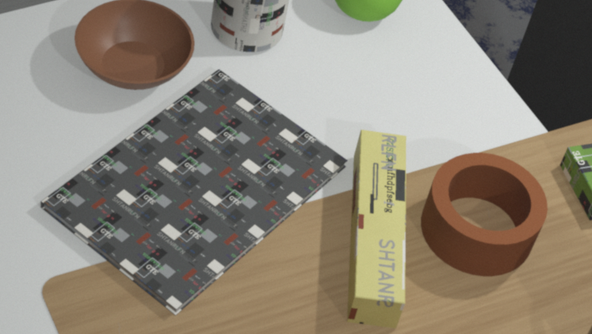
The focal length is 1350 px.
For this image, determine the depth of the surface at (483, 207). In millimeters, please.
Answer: 1273 mm
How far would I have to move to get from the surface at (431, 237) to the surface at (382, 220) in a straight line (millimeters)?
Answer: 57 mm
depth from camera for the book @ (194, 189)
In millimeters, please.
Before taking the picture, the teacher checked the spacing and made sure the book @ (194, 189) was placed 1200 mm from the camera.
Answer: 1200 mm
